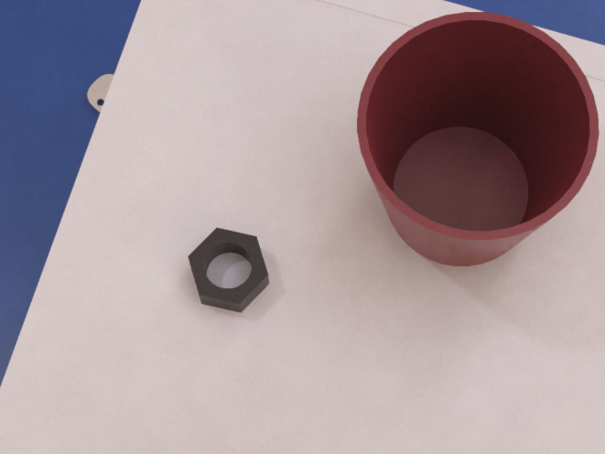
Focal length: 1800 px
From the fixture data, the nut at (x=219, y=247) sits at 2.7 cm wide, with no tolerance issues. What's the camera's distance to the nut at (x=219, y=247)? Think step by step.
Physical span ≈ 2.7 cm (as stated)
Endpoints: (195, 280), (263, 260)
Span in pixels = √((263 − 195)² + (280 − 260)²) = 71 px
Distance from the camera = focal length × physical span ÷ span in pixels = 1800 × 2.7 ÷ 71 = 68.5 cm
